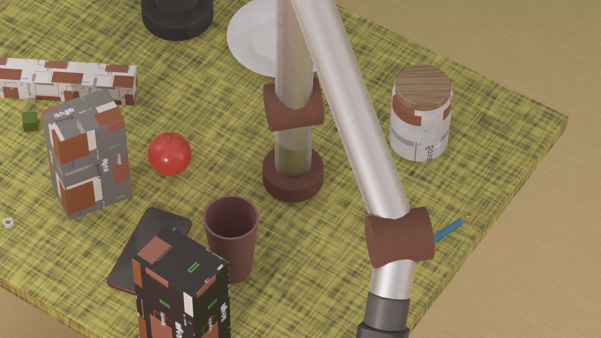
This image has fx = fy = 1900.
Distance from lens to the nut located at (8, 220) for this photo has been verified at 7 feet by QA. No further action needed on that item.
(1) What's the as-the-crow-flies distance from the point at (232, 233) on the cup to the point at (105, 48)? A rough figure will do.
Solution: 1 foot
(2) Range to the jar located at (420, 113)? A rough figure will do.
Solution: 7 feet
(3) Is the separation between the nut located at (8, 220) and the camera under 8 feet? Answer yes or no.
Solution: yes
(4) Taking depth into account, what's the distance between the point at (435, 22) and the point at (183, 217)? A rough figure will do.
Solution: 3 feet
